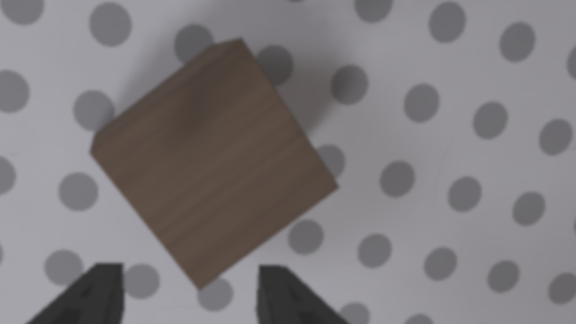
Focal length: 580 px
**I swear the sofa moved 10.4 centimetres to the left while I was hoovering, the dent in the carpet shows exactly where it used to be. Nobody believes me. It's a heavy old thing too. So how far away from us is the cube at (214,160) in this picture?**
14.5 centimetres, roughly.

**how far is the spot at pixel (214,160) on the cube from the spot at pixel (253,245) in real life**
Estimated: 2.5 centimetres.

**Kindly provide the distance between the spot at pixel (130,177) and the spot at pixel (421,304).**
Somewhere around 13 centimetres.

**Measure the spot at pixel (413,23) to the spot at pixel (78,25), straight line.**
About 10.6 centimetres.

